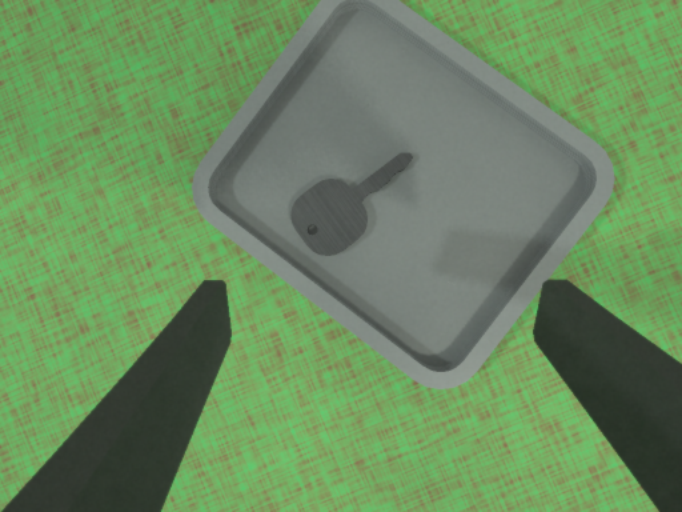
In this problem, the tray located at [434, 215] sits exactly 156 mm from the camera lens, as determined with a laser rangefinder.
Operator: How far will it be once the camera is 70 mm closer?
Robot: That comes to 86 mm.
